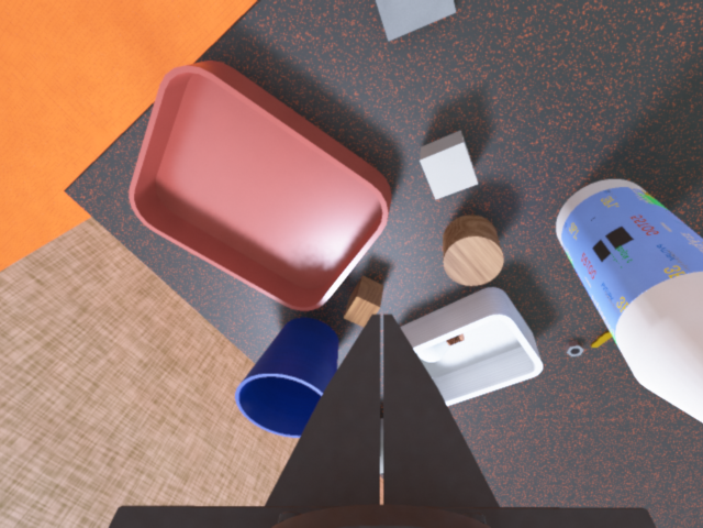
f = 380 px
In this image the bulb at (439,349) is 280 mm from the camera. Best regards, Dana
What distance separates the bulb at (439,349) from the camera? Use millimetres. 280 mm
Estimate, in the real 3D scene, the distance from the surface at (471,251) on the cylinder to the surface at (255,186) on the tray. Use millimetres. ~147 mm
